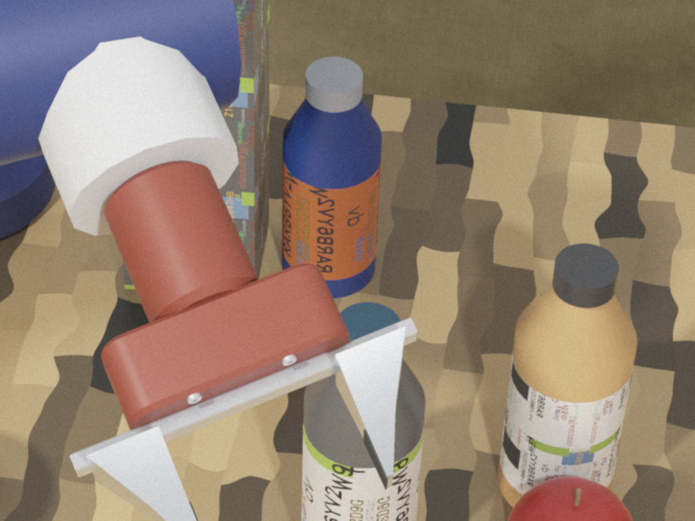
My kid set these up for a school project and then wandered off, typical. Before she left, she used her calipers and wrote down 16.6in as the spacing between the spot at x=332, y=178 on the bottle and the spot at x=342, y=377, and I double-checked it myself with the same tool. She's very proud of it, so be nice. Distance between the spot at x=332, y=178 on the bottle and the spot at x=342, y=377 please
16.6in

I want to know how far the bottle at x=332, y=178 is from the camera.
43.8in

